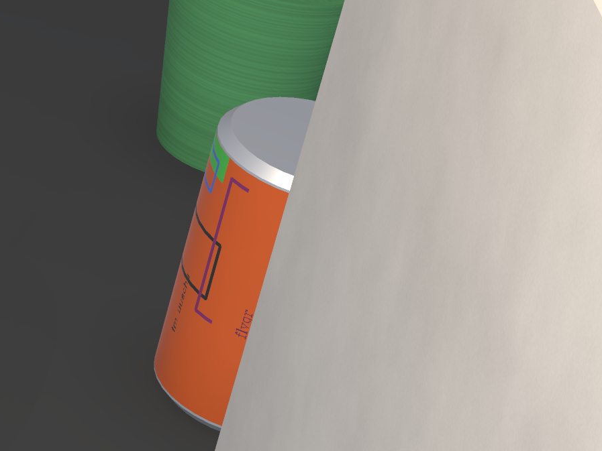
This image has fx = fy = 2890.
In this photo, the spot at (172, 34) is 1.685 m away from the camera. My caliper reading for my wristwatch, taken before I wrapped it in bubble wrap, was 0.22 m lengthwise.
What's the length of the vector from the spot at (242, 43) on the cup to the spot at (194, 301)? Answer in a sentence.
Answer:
The distance from the spot at (242, 43) on the cup to the spot at (194, 301) is 0.253 m.
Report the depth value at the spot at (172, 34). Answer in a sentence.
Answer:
The camera sees the spot at (172, 34) at a depth of 1.685 m.
